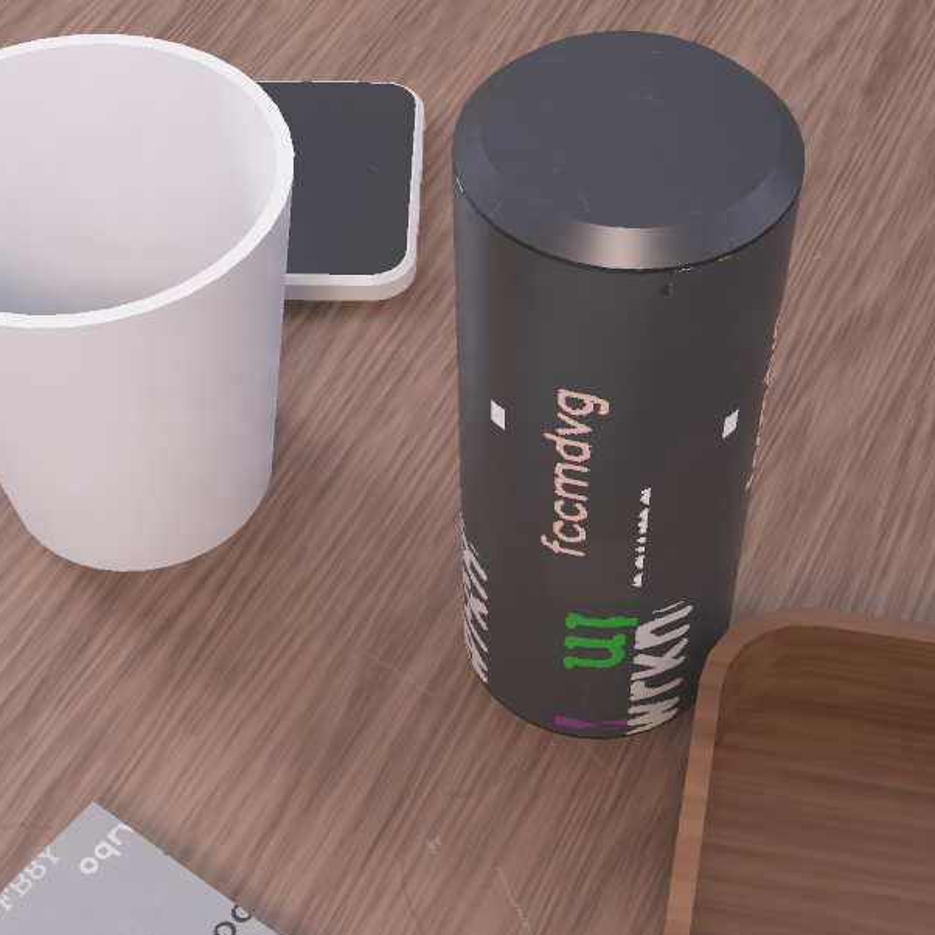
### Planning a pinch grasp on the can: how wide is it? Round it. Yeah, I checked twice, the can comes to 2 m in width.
It looks closer to 2 inches, so I'd double-check that 2 m.

